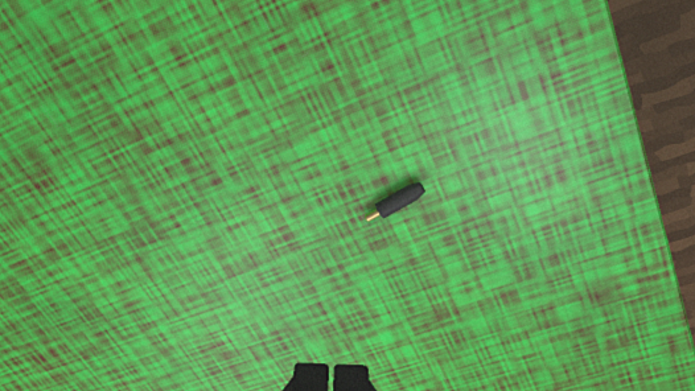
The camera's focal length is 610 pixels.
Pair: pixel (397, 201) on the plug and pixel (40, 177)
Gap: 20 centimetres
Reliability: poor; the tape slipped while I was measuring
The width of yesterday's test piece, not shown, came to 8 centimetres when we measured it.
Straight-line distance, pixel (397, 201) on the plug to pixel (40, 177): 24 centimetres.
